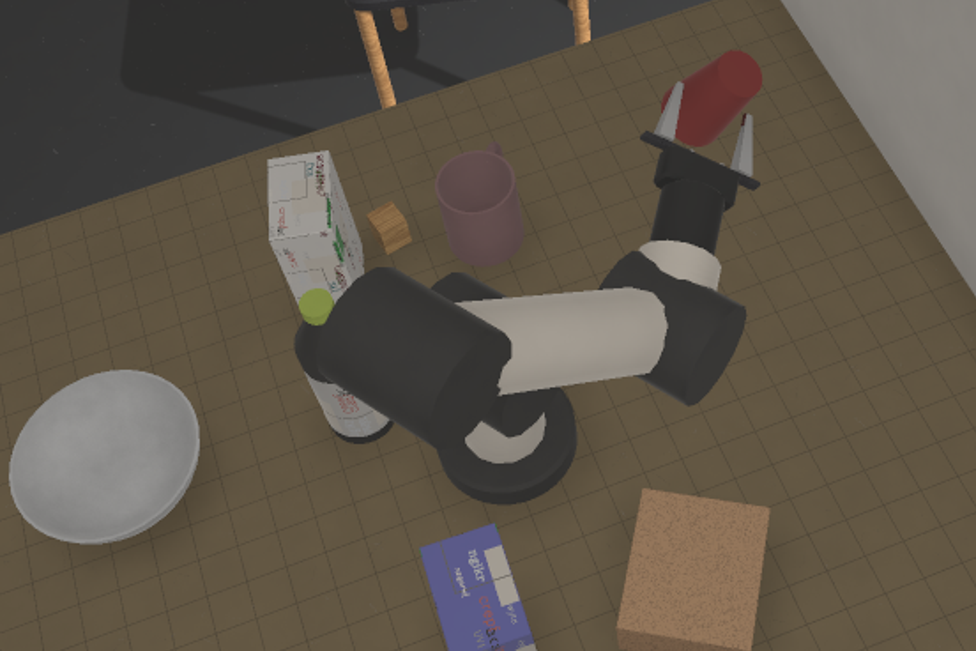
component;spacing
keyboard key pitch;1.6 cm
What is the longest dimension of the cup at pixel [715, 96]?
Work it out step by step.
Depth ≈ 130.8 cm
Opposite edges: (676, 134), (747, 56)
Apparent size = sqrt((747 - 676)^2 + (134 - 56)^2) = 105 px
Focal length ≈ 1320 px
Actual size = depth * apparent size / focal length = 130.8 * 105 / 1320 = 10.4 cm
